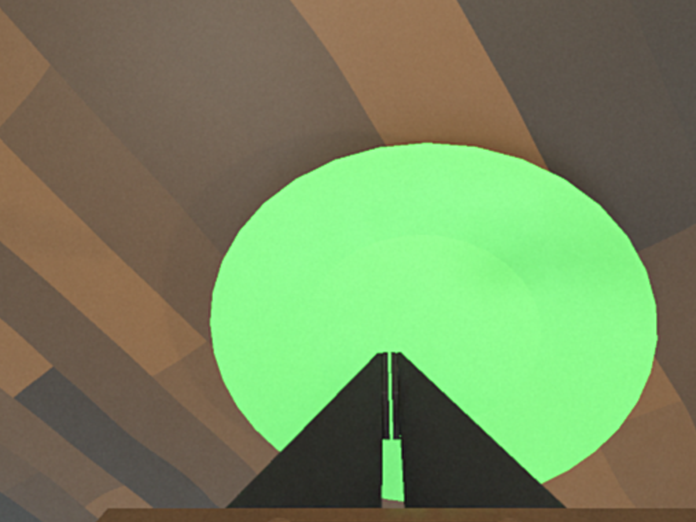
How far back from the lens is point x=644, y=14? 16.1 centimeters
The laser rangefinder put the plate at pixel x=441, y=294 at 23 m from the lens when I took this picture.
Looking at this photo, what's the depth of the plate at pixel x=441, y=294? That 23 m doesn't fit this picture. I'd estimate 22.7 centimeters.
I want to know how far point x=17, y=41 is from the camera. 20.5 centimeters
